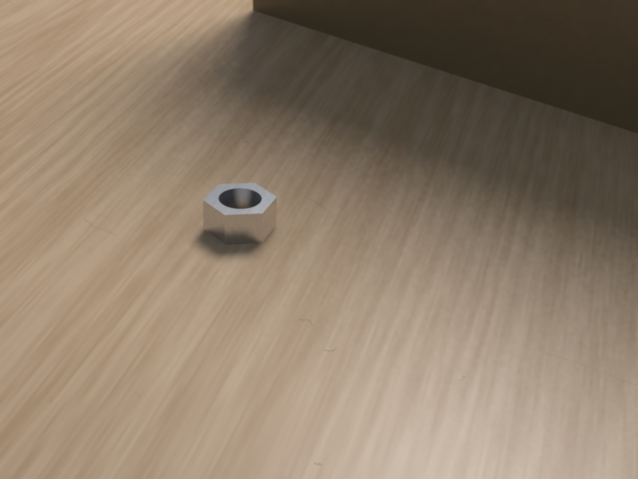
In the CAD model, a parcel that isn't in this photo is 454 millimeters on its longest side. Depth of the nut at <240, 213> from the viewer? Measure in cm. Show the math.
Actual span ≈ 2.2 cm
Opposite edges: (203, 213), (276, 213)
Apparent span = 276 − 203 = 73 px
Focal length ≈ 1050 px
Distance = focal length × actual span / apparent span = 1050 × 2.2 / 73 = 31.6 cm
